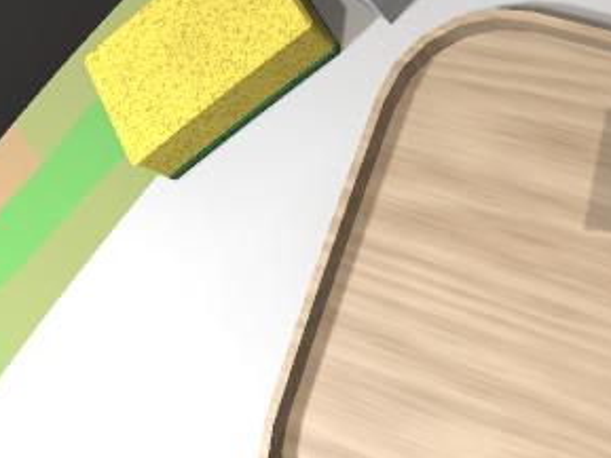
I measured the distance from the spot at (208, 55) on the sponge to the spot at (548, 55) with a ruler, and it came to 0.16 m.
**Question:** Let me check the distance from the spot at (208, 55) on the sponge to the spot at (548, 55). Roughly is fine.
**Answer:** 0.16 m.

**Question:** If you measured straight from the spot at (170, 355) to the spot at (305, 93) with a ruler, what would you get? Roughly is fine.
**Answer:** 0.15 m.

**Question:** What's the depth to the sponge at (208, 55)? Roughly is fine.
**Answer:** 0.41 m.

